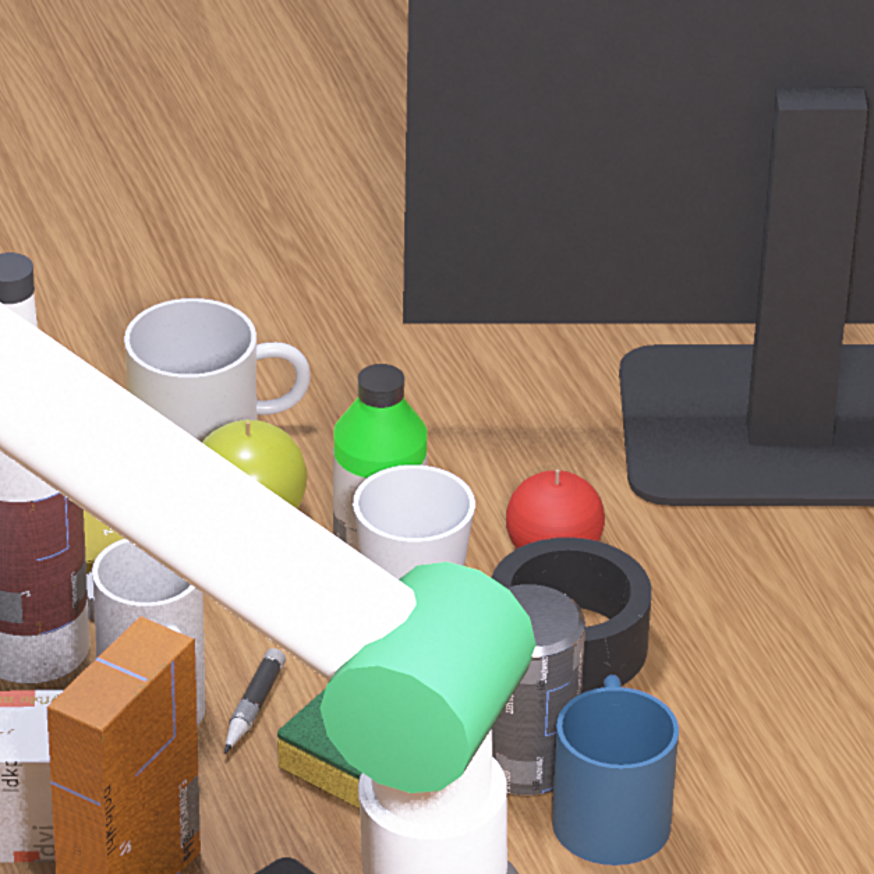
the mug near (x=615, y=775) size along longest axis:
0.11 meters
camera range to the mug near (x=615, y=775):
2.36 meters
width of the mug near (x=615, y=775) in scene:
0.07 meters
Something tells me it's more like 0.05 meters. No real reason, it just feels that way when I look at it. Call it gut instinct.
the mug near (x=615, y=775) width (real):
0.07 meters
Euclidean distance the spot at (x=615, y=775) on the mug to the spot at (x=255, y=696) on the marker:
0.26 meters
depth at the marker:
2.52 meters
